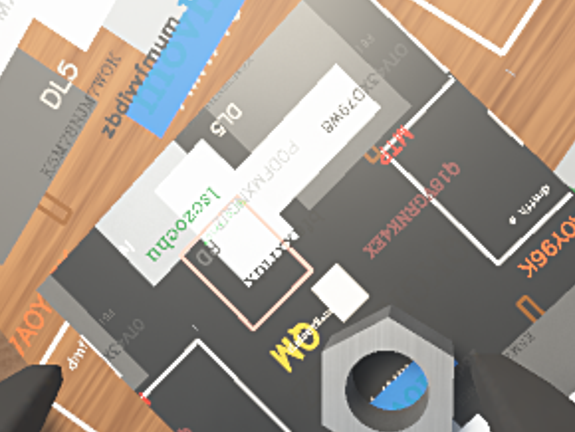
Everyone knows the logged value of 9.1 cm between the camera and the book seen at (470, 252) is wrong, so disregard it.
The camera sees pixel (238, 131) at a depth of 24.4 cm.
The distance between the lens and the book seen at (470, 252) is 23.3 cm.
